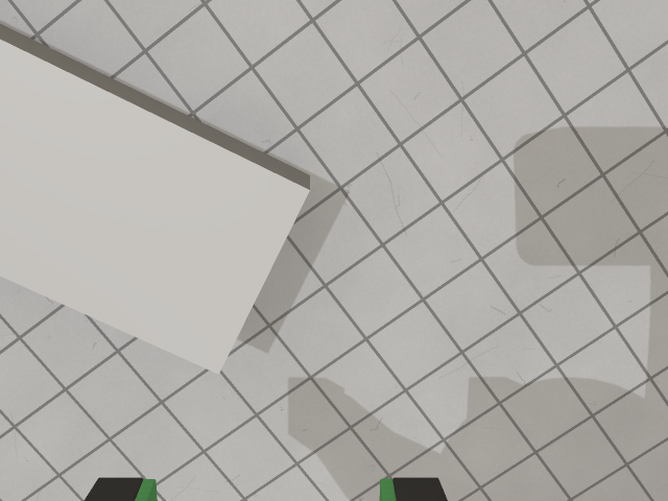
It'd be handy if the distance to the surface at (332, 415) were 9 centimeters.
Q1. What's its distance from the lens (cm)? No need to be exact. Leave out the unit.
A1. 23

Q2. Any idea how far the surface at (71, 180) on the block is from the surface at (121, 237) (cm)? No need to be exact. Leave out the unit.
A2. 2

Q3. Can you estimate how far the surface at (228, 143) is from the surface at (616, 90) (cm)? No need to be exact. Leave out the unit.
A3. 11

